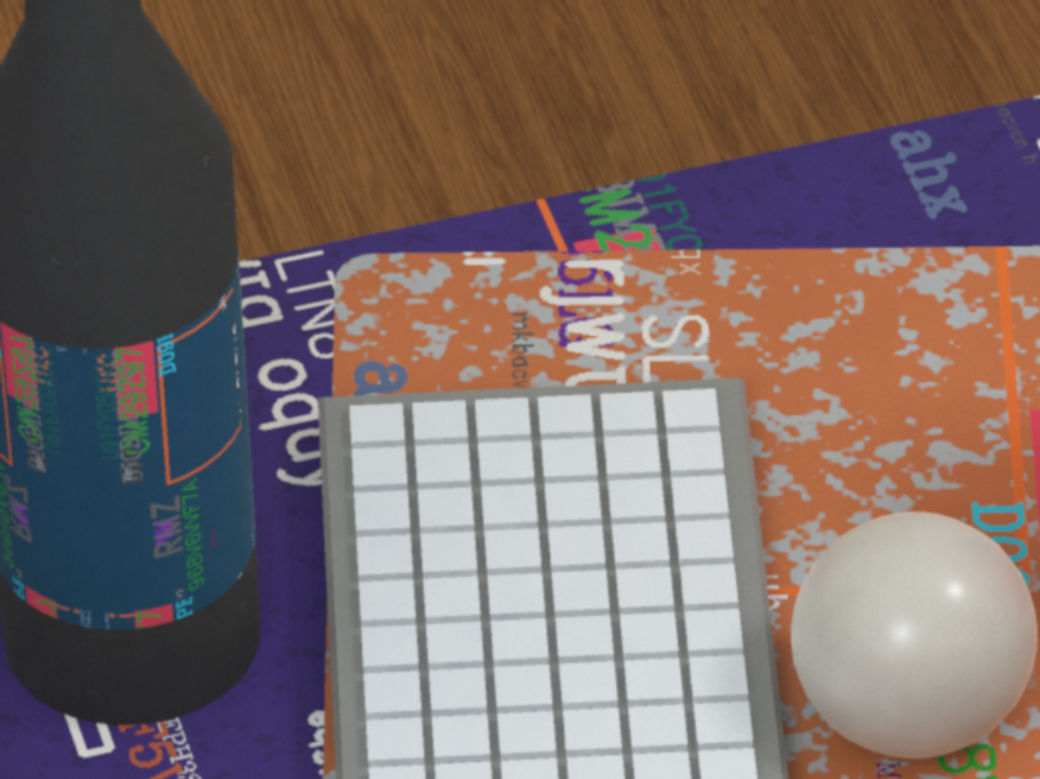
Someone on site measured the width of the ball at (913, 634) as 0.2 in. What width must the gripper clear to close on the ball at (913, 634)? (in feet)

About 0.2 feet, going by the photo. Is 0.2 in a typo?

